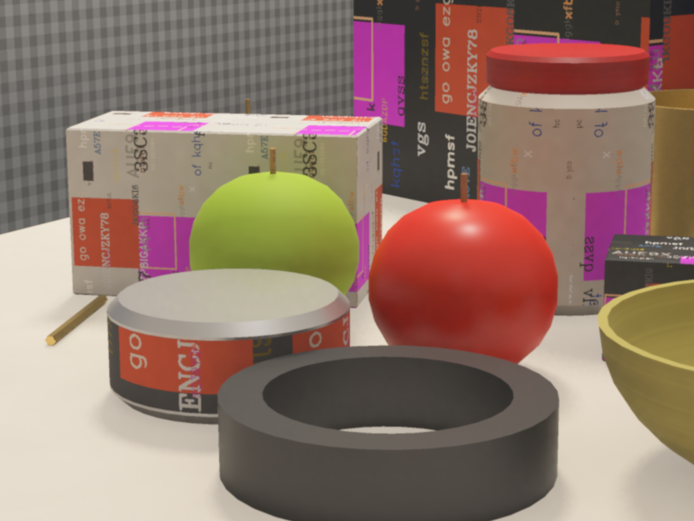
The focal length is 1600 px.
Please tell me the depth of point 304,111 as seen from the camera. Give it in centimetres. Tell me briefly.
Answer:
138.5 cm.
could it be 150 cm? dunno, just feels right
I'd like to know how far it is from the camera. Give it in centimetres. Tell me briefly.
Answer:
Looks like 138.5 cm.
